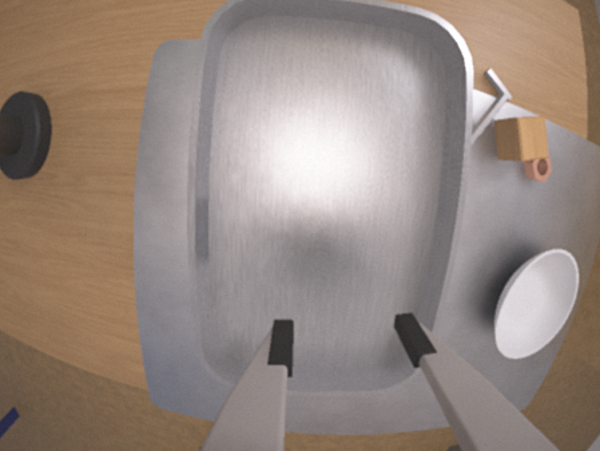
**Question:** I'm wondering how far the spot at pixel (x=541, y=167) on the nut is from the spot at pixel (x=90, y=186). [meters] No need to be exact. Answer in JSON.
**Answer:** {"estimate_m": 0.42}

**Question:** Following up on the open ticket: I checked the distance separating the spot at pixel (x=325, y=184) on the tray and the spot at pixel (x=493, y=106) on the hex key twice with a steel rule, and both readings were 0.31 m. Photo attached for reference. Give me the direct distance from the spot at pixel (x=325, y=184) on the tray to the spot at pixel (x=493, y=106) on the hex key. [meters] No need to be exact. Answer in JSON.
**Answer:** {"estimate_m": 0.31}

